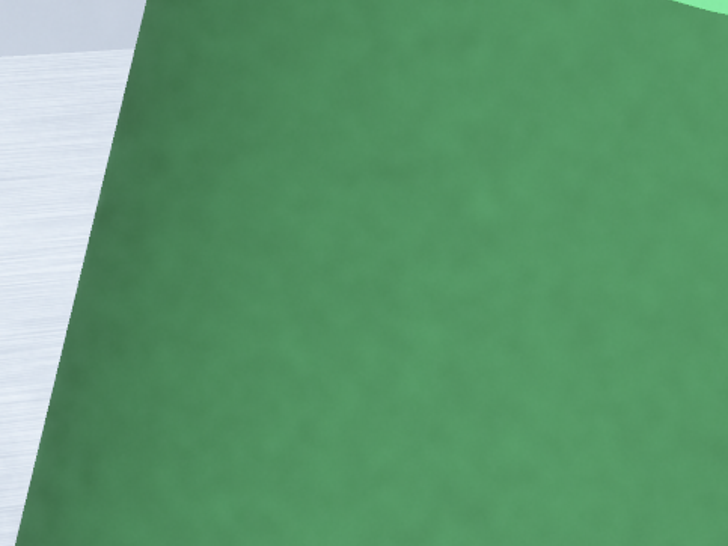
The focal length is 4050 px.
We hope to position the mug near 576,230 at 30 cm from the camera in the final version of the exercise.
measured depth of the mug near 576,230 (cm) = 26.9
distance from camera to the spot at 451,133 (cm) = 26.9
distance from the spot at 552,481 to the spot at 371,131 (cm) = 2.8
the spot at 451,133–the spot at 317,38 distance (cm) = 1.2
